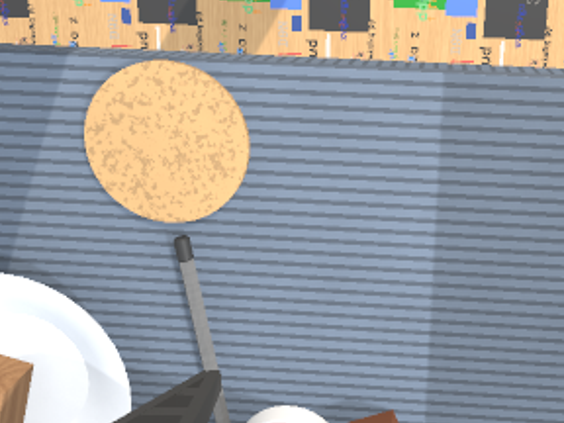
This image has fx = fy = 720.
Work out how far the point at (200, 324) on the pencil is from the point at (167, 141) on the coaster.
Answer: 11.5 centimeters.
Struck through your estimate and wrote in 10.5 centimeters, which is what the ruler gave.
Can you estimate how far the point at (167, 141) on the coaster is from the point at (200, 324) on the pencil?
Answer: 10.5 centimeters.
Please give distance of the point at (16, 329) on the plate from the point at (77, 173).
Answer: 10.5 centimeters.
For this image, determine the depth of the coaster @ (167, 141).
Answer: 39.4 centimeters.
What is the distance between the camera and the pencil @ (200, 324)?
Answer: 42.2 centimeters.
